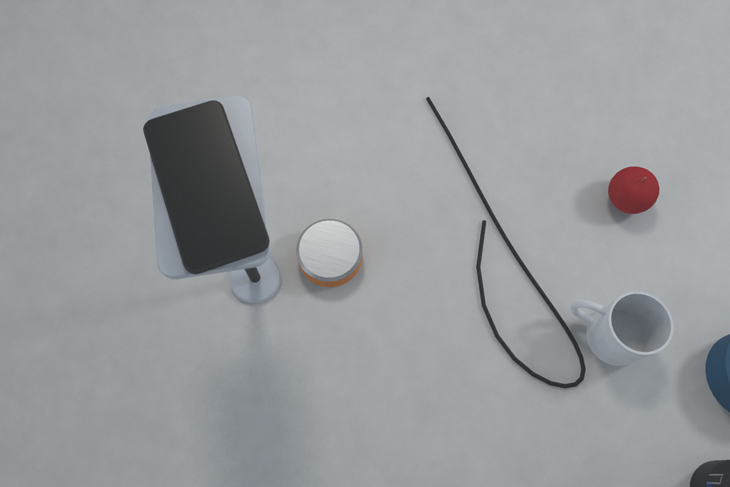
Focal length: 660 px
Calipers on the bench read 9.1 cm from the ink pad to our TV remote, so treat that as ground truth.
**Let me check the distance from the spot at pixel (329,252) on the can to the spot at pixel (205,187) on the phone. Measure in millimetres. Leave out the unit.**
293

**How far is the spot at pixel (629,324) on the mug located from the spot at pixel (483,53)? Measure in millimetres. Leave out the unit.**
442

